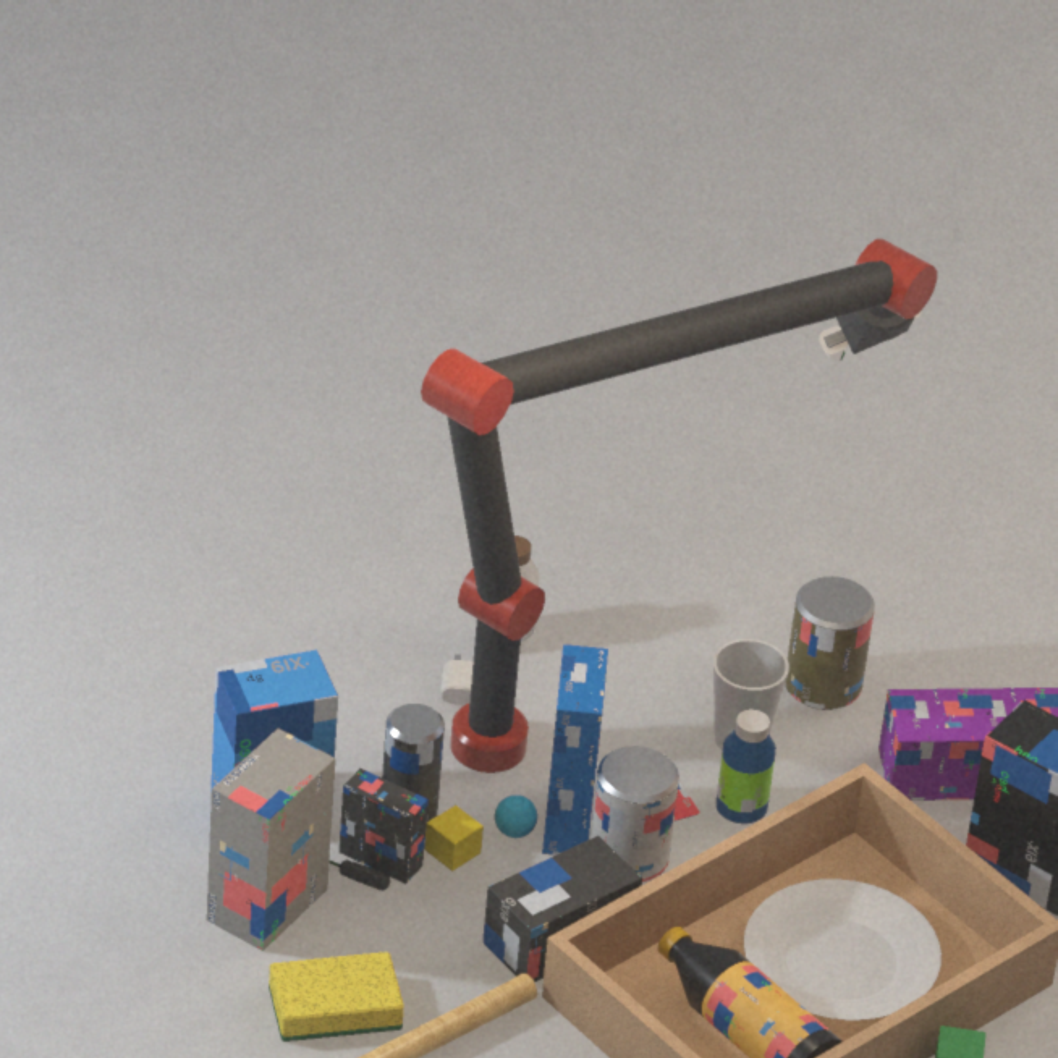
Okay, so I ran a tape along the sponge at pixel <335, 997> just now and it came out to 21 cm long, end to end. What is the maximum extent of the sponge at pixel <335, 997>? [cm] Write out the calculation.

Real size = 21.0 cm (given)
There's nothing to calculate: the length is 21.0 cm.
